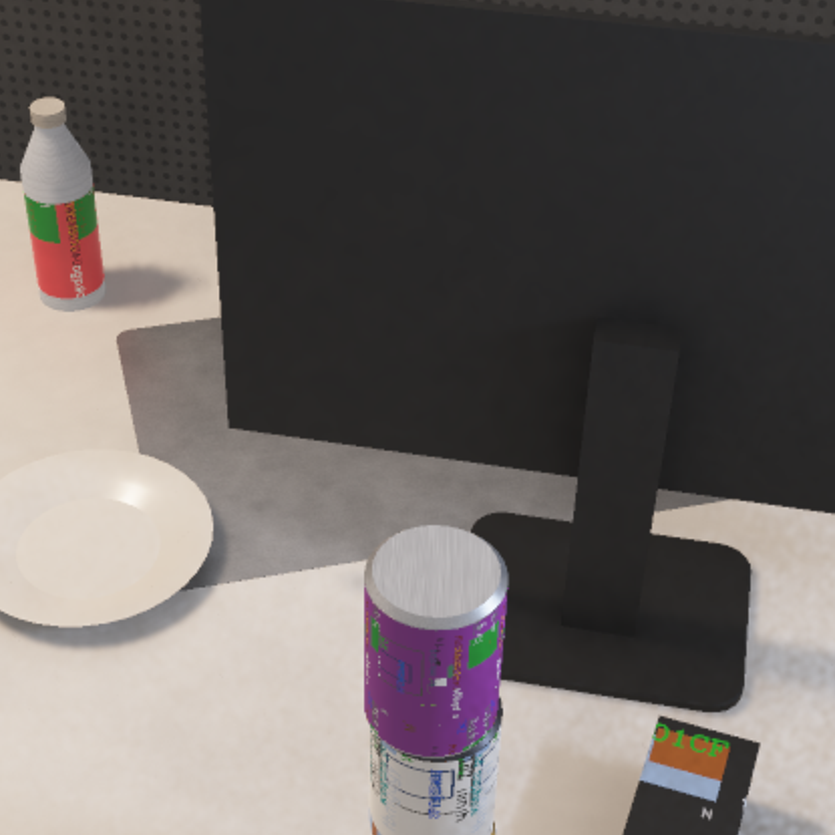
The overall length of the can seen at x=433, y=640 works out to 0.125m.
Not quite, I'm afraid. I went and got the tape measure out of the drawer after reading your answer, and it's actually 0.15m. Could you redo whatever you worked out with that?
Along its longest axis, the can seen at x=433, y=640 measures 0.15m.
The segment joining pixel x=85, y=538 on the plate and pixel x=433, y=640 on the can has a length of 0.672m.
